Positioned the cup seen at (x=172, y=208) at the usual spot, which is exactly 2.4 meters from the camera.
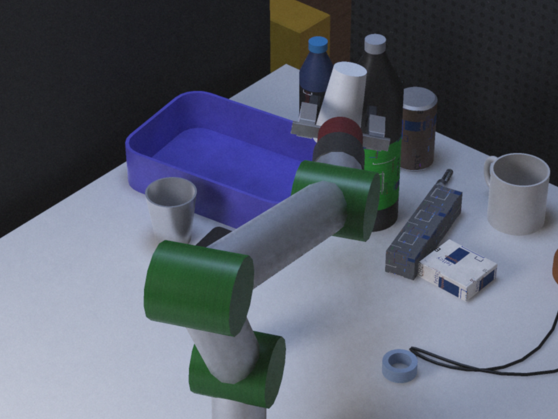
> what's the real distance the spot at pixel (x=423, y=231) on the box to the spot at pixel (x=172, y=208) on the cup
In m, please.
0.38 meters
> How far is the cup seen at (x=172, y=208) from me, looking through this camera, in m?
2.4 meters
